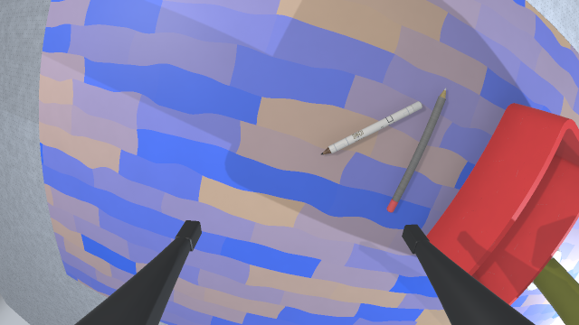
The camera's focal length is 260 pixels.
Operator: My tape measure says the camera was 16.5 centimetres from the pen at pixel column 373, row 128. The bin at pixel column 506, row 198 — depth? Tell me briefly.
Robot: 13.3 centimetres from the camera.
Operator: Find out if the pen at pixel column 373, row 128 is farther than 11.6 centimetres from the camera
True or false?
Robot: true
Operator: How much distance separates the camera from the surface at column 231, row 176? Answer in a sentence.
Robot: It's 18.7 centimetres away.
